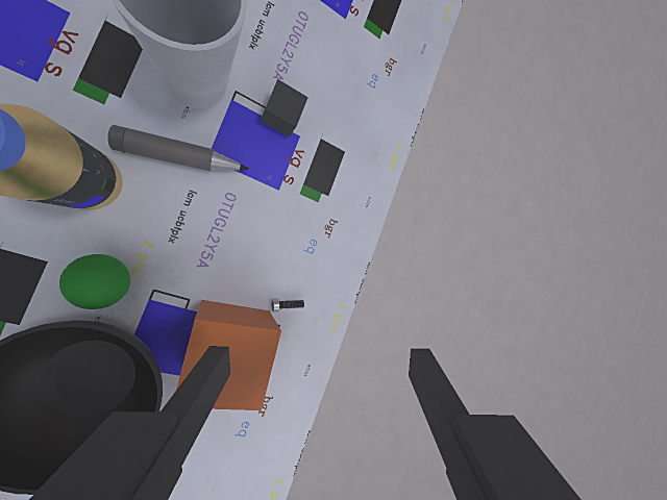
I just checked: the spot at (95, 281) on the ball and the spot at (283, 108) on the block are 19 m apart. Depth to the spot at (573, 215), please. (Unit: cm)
143.8 cm
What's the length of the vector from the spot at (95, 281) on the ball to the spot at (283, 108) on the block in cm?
Roughly 18.9 cm. The 19 m figure must have the wrong number or unit.
